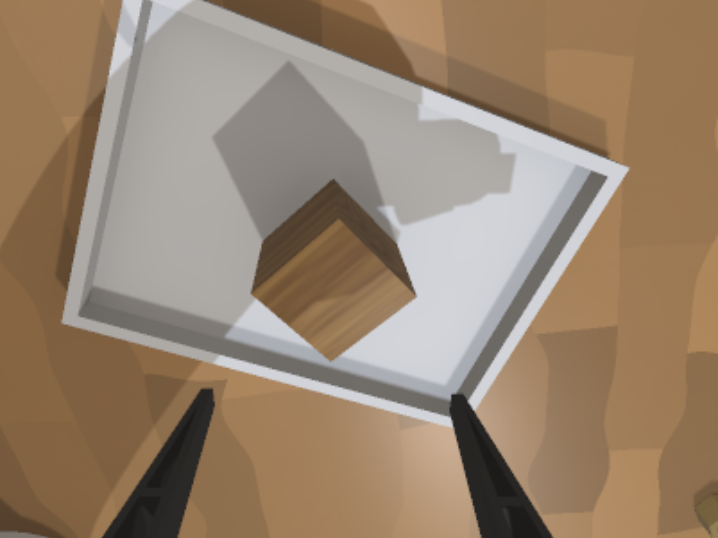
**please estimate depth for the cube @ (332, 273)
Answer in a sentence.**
The depth is 13.8 cm.

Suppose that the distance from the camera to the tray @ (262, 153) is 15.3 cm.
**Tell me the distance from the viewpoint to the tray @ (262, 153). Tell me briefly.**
15.3 cm from the camera.

